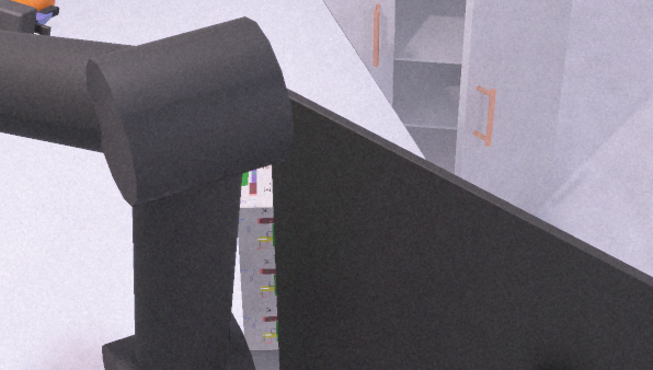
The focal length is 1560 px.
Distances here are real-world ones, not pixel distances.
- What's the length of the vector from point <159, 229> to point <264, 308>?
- ~0.467 m
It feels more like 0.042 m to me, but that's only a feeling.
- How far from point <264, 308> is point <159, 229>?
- About 0.467 m.
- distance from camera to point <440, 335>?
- Around 1.233 m.
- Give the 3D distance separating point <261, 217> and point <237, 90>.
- Straight line: 0.474 m.
